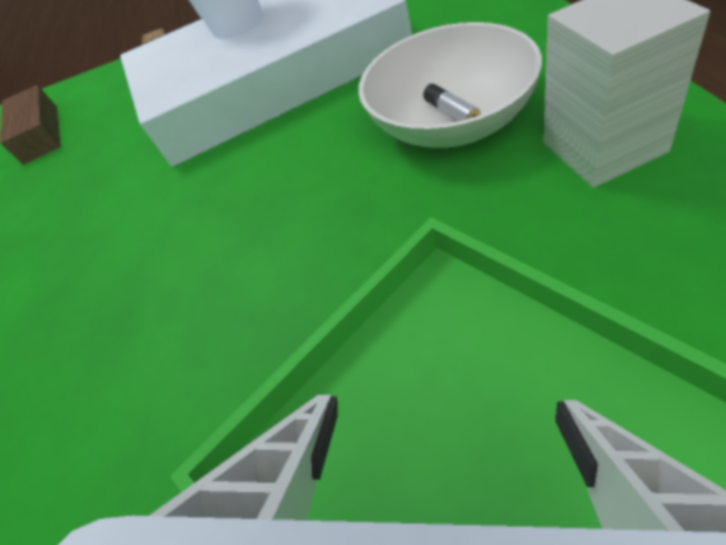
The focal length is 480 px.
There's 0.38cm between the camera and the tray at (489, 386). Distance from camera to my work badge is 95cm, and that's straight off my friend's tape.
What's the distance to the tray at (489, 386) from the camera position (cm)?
0.38cm can't be right. It looks like about 22.2cm.
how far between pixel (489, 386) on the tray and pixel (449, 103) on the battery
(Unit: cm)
Approximately 21cm.
